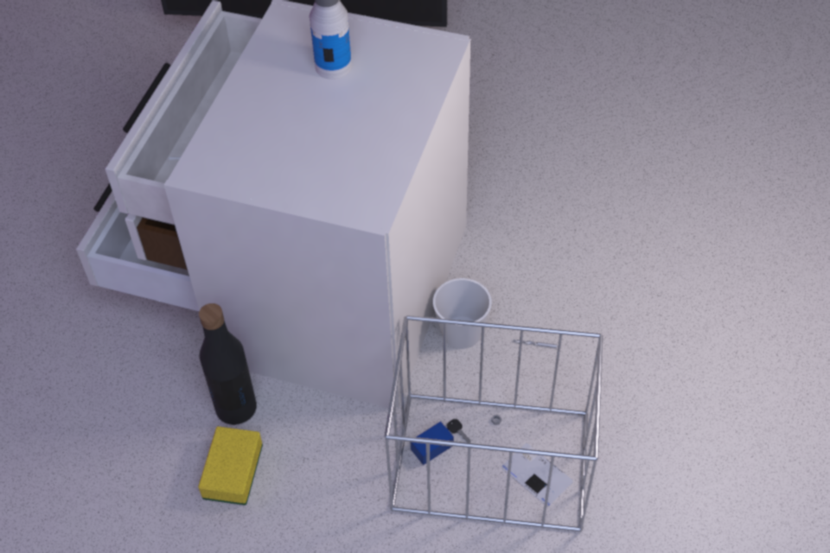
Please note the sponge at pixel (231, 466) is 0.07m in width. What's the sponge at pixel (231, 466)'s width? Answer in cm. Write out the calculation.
Actual span = 7.0 cm (given)
There's nothing to calculate: the width is 7.0 cm.
